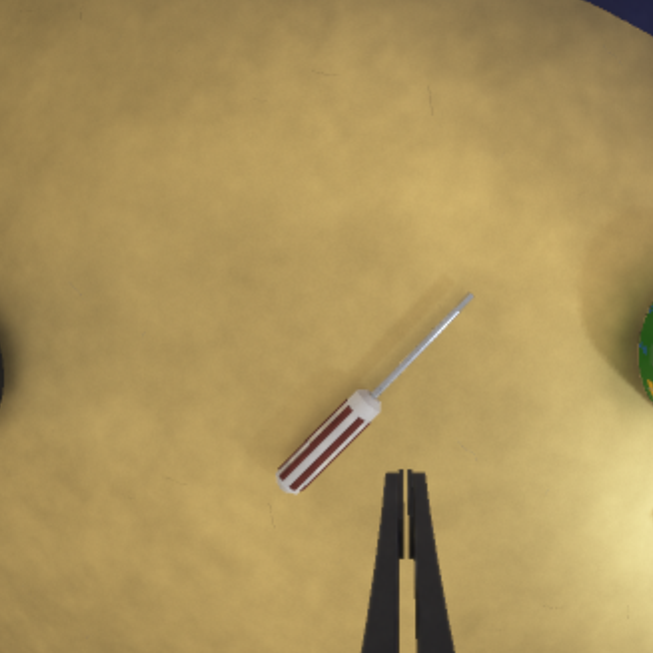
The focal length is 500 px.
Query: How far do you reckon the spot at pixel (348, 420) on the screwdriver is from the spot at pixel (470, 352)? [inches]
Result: 2.6in.
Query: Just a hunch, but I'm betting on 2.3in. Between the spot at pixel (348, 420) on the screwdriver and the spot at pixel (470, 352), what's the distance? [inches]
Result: 2.6in.
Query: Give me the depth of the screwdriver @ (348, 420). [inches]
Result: 8.8in.
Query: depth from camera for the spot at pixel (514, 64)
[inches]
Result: 8.4in.
